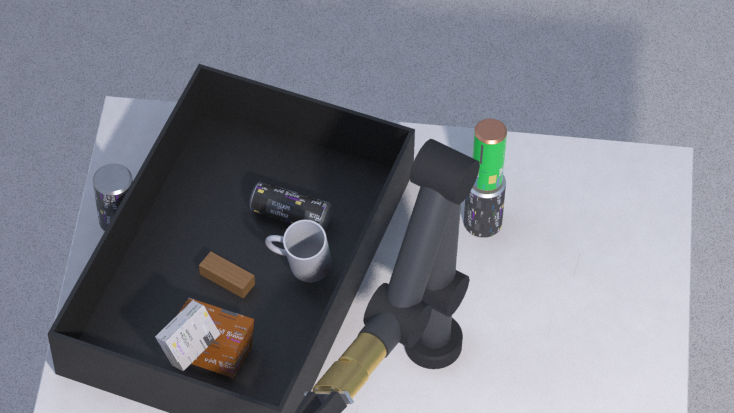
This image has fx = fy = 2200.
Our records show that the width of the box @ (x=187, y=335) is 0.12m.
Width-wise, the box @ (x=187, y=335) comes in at 0.12m.
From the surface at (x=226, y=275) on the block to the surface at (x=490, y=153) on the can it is 0.62m.
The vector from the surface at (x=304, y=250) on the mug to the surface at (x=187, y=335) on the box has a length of 0.38m.
